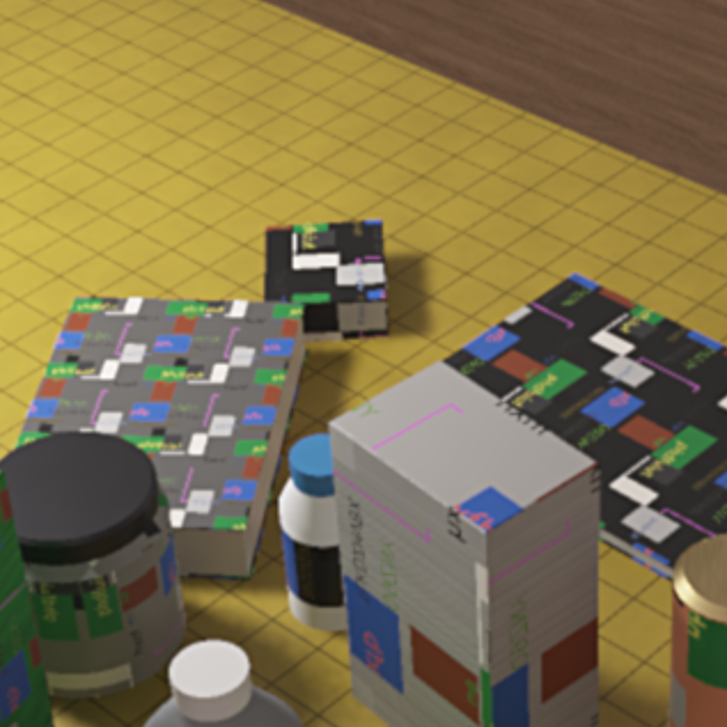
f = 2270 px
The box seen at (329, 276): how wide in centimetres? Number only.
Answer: 6.6
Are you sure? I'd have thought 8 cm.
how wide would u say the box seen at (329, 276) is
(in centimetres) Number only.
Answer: 6.6
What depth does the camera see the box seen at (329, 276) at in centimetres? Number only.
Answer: 126.7
